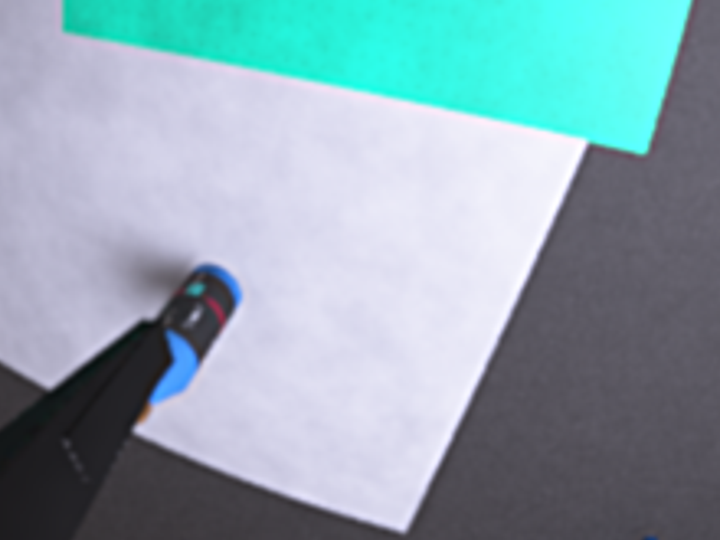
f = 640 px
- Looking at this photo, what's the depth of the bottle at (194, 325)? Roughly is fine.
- 57 centimetres
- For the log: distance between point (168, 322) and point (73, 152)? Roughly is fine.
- 21 centimetres
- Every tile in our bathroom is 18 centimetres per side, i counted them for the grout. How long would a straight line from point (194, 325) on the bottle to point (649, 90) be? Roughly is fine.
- 44 centimetres
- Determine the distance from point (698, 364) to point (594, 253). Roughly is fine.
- 40 centimetres
